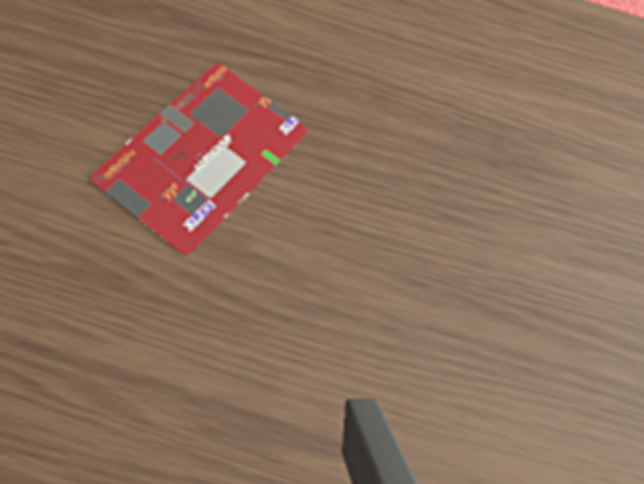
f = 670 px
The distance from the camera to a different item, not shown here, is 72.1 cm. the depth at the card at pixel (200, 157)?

about 29.1 cm

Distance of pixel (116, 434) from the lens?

about 22.8 cm

